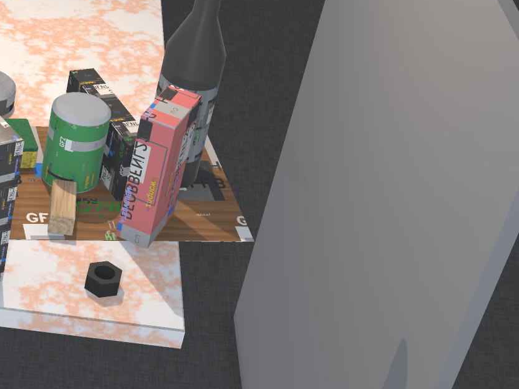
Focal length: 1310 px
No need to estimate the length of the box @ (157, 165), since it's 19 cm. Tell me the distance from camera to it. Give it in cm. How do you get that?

True span ≈ 19.0 cm, as given
Edges: (137, 245), (176, 86)
Span in the image = sqrt((176 - 137)^2 + (245 - 86)^2) = 164 px
Distance from the camera = focal length * true span / span in the image = 1310 * 19.0 / 164 = 151.8 cm
